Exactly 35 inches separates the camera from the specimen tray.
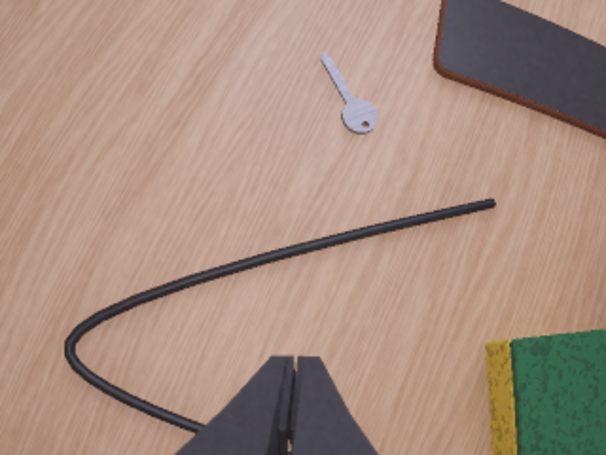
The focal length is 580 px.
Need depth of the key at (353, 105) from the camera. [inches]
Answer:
Depth: 12.3 inches.
